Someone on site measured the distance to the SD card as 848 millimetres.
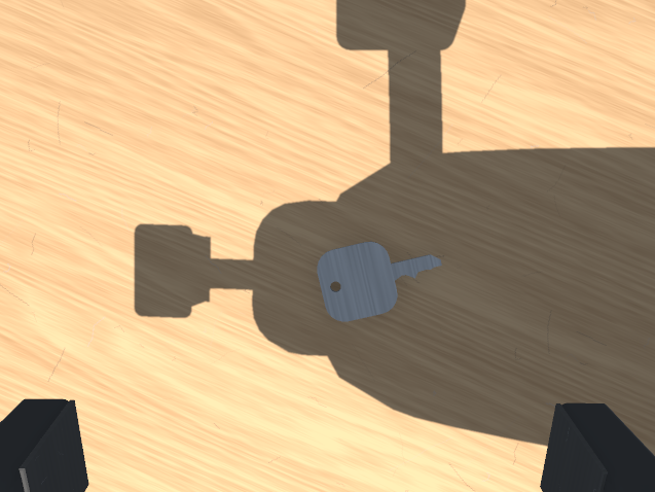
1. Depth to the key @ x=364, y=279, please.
194 millimetres.
